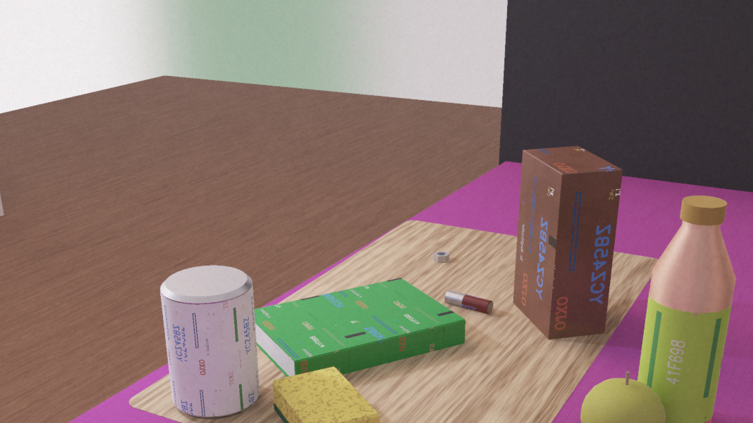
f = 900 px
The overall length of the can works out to 126 mm.
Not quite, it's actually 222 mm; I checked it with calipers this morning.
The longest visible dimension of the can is 222 mm.
